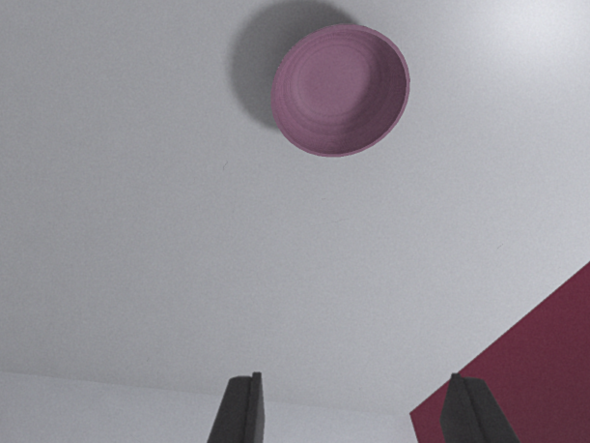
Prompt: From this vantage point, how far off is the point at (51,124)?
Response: ~37.1 centimetres

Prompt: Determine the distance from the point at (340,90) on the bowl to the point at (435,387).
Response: ~58.3 centimetres

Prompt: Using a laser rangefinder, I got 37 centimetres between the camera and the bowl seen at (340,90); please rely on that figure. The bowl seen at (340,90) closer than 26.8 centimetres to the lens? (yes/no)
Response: no

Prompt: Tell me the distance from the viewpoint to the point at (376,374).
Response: ~70.1 centimetres

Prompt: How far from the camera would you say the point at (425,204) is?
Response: ~47 centimetres

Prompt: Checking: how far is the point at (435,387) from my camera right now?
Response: ~74.9 centimetres

